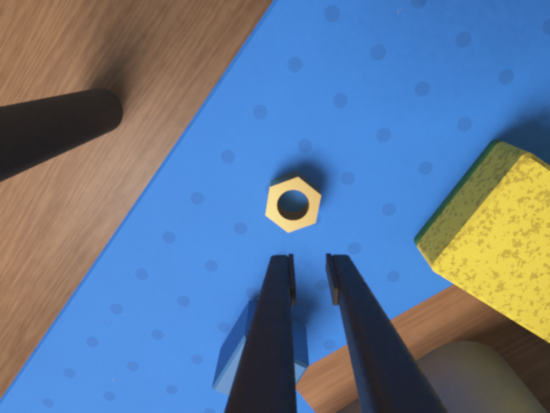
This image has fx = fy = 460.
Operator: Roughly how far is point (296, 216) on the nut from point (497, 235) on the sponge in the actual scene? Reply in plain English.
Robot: My estimate is 3.7 inches.
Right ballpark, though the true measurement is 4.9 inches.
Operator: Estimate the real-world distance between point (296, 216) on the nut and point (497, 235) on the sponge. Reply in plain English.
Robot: I get 4.9 inches.
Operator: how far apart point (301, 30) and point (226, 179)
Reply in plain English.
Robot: 4.2 inches
